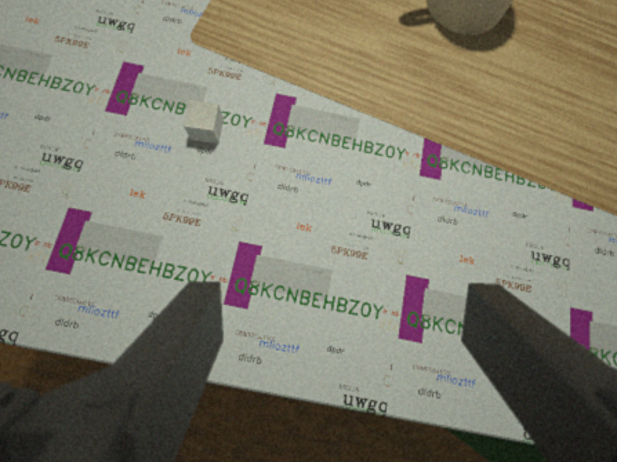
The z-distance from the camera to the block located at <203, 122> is 33.9 centimetres.
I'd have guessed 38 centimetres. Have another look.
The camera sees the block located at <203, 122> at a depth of 33.9 centimetres.
